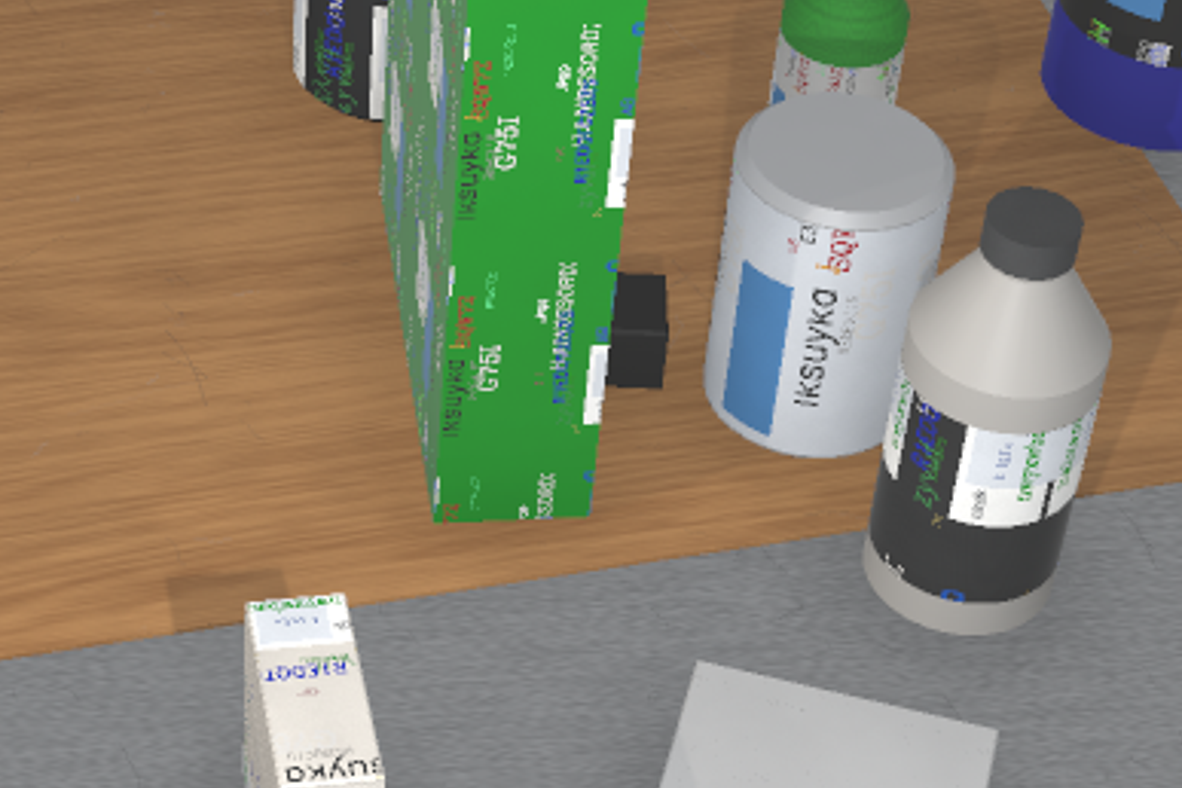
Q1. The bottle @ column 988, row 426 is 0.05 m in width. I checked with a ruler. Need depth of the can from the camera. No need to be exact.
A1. about 0.85 m

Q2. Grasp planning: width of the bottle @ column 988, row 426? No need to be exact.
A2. 0.05 m

